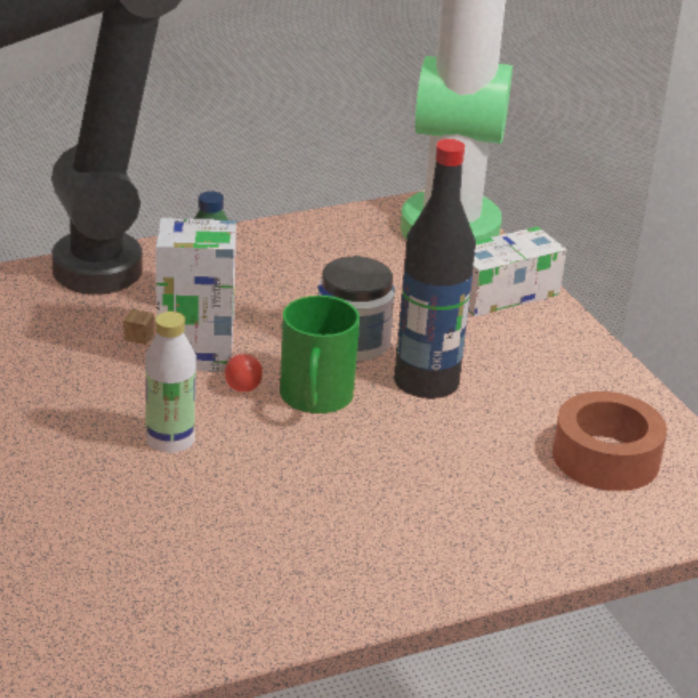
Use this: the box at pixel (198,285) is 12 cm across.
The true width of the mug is 11 cm.
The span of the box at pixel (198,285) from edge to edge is 12 cm.
